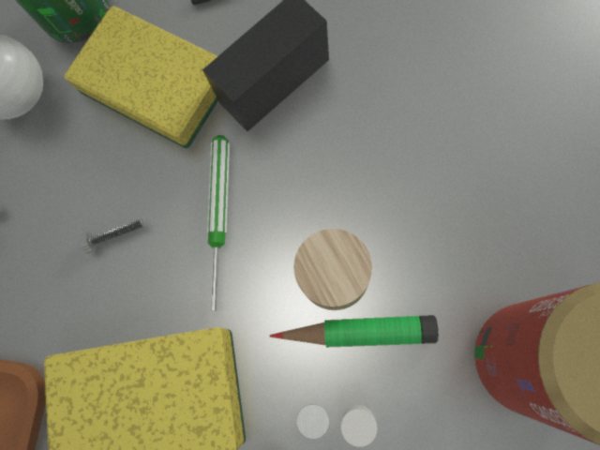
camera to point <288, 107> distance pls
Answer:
0.378 m.
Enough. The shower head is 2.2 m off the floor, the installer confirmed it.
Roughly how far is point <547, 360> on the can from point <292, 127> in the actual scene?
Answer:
0.226 m.
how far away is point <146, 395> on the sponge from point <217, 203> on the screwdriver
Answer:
0.125 m.
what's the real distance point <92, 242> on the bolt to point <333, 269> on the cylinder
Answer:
0.164 m.
